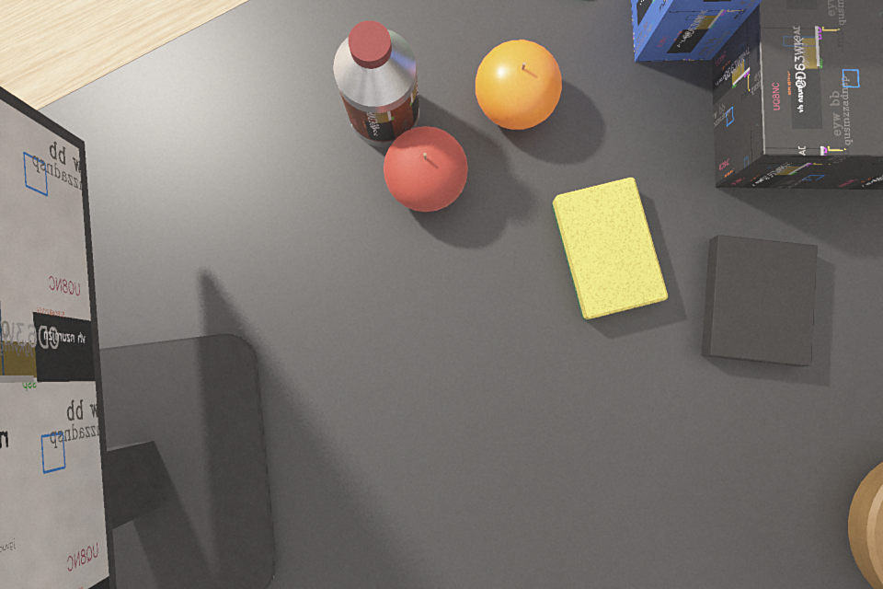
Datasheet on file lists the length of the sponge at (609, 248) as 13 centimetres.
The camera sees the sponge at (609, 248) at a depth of 74 centimetres.
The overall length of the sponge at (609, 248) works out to 13 centimetres.
